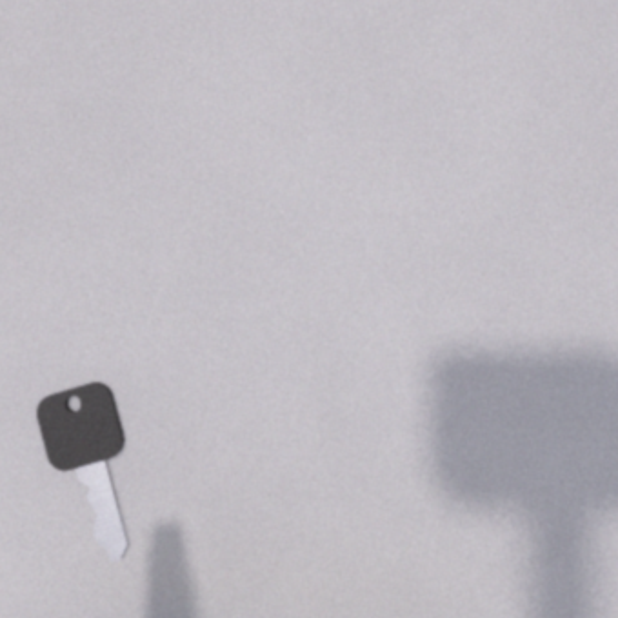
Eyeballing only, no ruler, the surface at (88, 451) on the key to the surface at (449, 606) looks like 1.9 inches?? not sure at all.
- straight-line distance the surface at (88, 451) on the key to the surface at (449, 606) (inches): 3.8
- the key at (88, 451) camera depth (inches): 8.1
